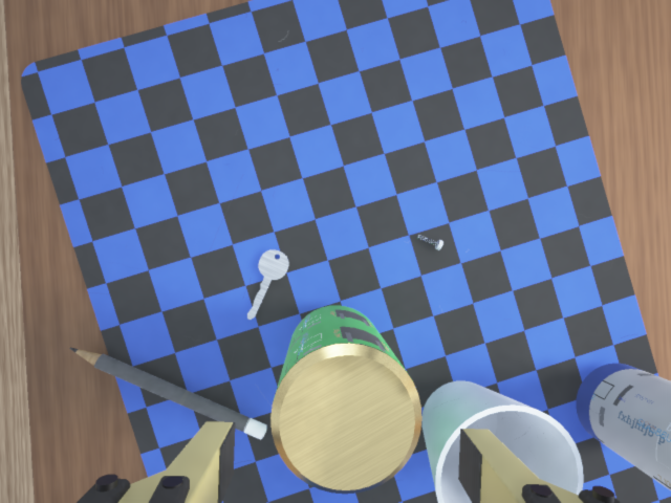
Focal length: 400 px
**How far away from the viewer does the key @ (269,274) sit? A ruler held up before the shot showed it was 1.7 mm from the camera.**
That 1.7 mm doesn't fit this picture. I'd estimate 288 mm.

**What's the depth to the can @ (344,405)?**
about 171 mm

